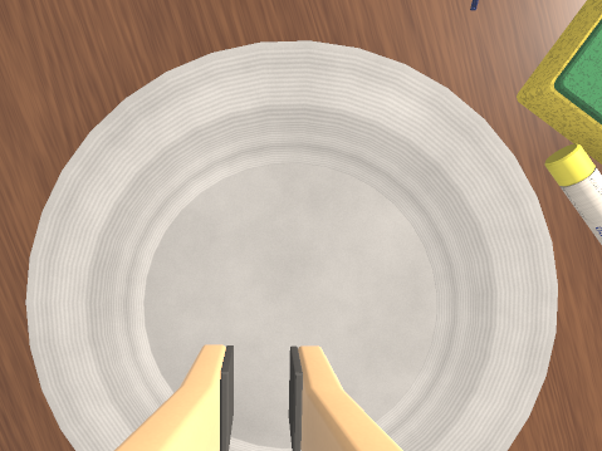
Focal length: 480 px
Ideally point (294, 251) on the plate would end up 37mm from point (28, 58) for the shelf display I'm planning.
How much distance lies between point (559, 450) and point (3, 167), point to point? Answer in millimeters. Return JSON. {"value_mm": 340}
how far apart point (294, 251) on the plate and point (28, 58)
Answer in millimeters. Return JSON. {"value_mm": 168}
